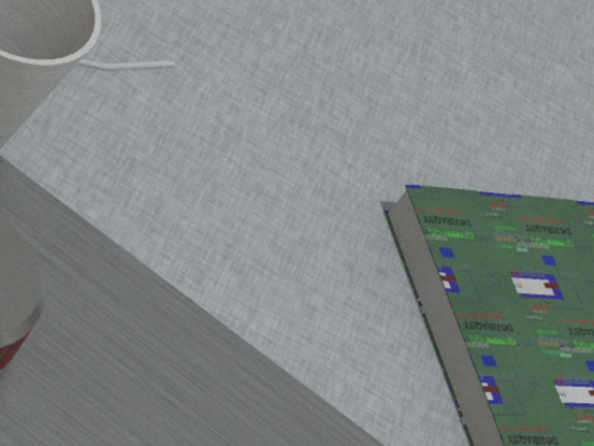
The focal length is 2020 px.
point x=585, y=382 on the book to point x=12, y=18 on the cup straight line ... 13.4 inches
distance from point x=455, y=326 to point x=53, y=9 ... 10.1 inches
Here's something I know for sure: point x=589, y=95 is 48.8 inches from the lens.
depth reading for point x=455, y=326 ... 40.3 inches
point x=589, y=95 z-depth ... 48.8 inches
